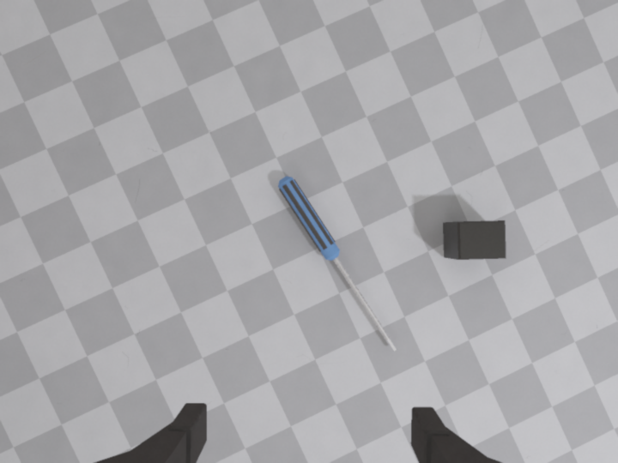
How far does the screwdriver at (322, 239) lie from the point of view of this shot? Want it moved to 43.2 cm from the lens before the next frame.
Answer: 38.7 cm
